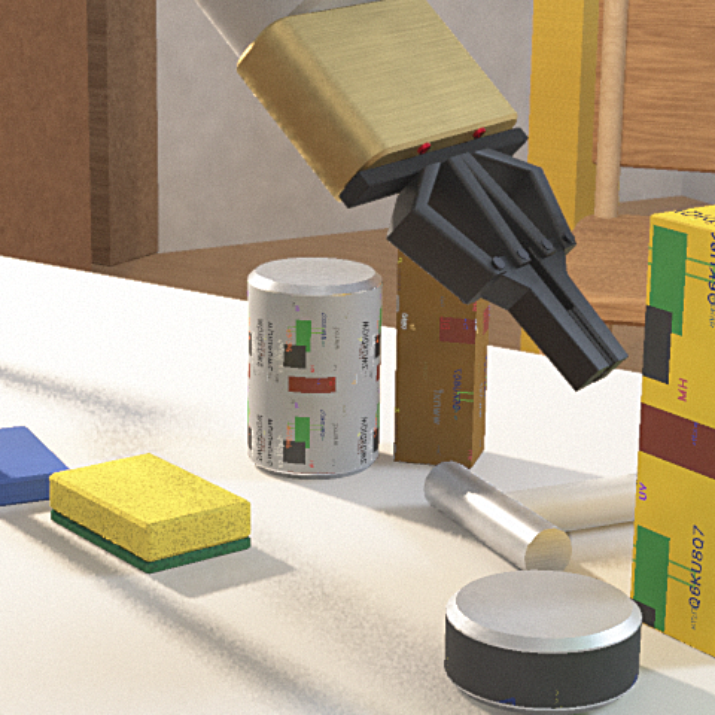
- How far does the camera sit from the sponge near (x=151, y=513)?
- approximately 1051 millimeters
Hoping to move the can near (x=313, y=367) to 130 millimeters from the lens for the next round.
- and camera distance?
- approximately 1161 millimeters
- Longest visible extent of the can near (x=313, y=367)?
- approximately 124 millimeters
